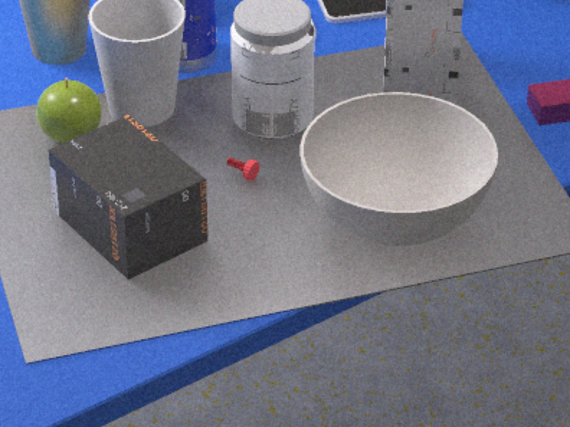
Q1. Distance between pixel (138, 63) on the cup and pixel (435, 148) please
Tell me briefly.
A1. Looks like 0.9 ft.

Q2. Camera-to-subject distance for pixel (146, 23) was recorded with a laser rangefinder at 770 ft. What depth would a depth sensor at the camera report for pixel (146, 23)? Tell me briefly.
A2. That 770 ft doesn't fit this picture. I'd estimate 6.3 ft.

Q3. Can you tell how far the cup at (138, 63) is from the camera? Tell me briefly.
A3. Its depth is about 6.1 ft.

